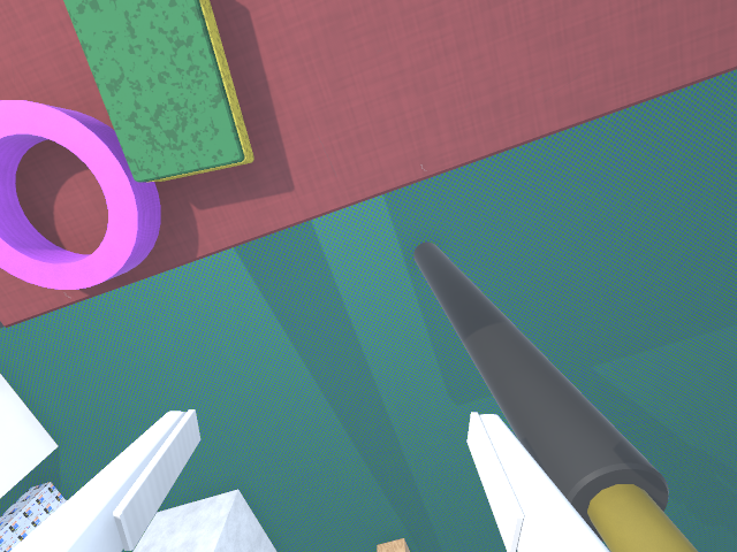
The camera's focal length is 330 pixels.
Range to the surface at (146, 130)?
The surface at (146, 130) sits 18.5 centimeters from the camera.

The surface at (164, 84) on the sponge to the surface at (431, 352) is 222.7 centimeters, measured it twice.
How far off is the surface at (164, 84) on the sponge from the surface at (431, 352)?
The surface at (164, 84) on the sponge and the surface at (431, 352) are 222.7 centimeters apart.

